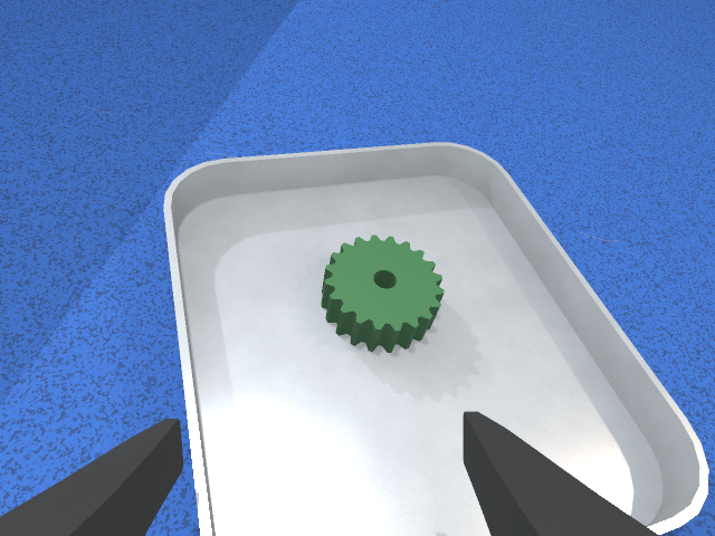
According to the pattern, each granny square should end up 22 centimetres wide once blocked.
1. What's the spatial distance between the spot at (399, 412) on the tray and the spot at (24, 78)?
31.3 centimetres
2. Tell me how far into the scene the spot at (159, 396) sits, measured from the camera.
20.2 centimetres
